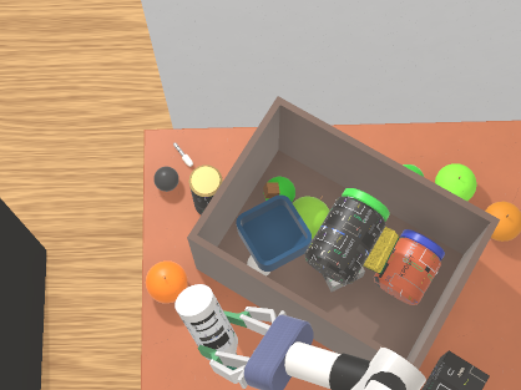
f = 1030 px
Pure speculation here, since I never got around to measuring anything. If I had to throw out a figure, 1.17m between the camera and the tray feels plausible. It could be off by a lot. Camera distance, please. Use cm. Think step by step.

Physical span ≈ 10.1 cm
Endpoints: (247, 248), (301, 217)
Span in pixels = √((301 − 247)² + (248 − 217)²) = 62 px
Distance from the camera = focal length × physical span ÷ span in pixels = 1030 × 10.1 ÷ 62 = 167.8 cm
